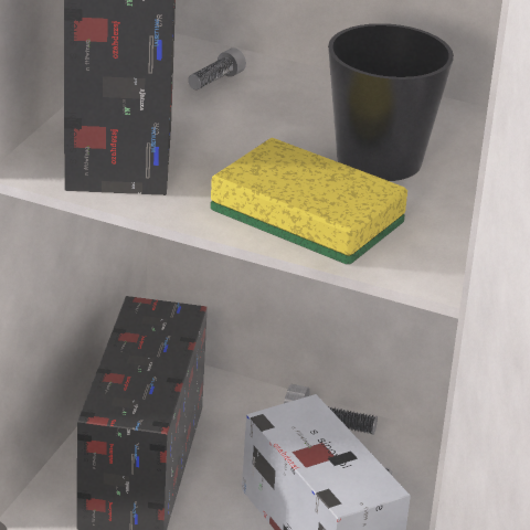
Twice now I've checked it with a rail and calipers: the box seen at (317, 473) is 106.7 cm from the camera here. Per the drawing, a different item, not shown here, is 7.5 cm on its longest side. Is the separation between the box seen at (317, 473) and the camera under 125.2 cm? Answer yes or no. Yes.
